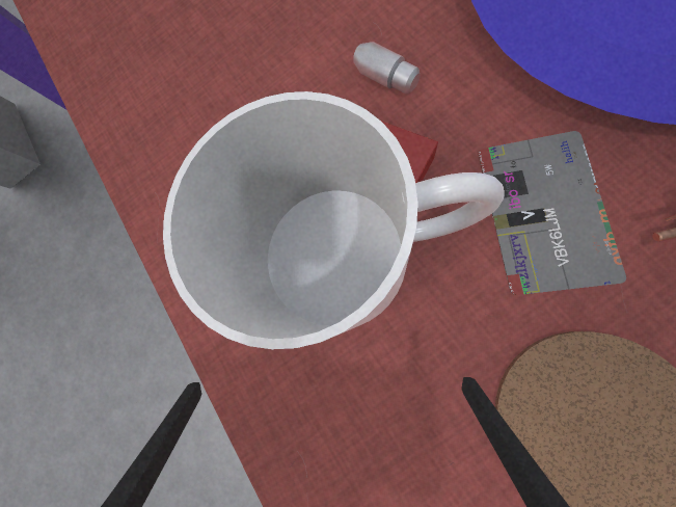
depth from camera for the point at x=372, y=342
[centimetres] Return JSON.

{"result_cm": 16.4}

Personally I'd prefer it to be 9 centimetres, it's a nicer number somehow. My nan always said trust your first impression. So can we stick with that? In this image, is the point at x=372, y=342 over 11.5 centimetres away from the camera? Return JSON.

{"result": true}

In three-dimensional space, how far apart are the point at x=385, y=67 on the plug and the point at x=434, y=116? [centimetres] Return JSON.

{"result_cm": 4.2}

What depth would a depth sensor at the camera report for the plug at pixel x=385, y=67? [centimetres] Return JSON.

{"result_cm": 17.6}

